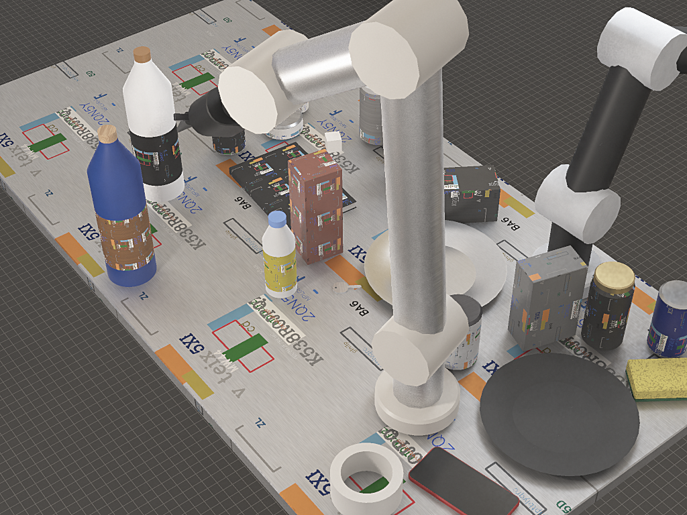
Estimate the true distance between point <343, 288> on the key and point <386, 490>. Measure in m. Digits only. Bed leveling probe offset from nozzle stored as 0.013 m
0.47
